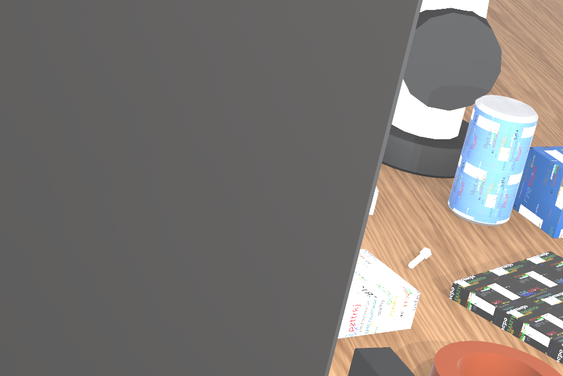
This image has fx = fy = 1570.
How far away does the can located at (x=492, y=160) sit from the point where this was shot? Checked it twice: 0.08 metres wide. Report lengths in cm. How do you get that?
Physical span = 8.0 cm (as stated)
Endpoints: (462, 151), (523, 169)
Span in the image = sqrt((523 - 462)**2 + (169 - 151)**2) = 64 px
Depth = focal length * physical span / span in the image = 1570 * 8.0 / 64 = 196.2 cm
